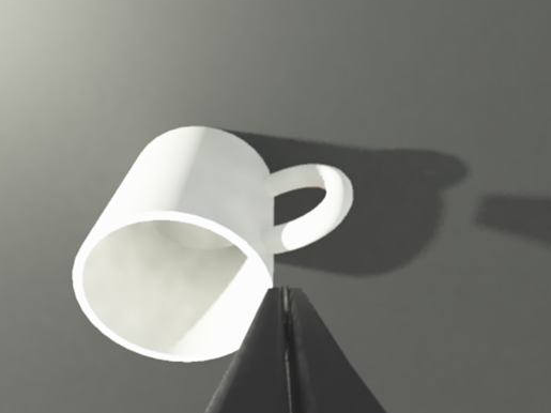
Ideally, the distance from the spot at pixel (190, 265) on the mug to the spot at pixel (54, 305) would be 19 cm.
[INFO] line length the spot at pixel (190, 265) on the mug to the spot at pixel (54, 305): 10.7 cm
